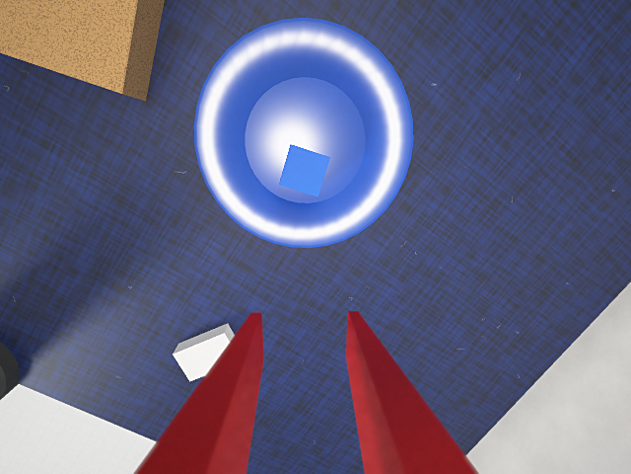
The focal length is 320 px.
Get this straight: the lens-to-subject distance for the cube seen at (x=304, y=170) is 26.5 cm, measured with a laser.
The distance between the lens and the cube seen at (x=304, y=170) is 26.5 cm.
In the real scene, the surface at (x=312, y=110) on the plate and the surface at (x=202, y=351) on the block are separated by 25.4 cm, point to point.
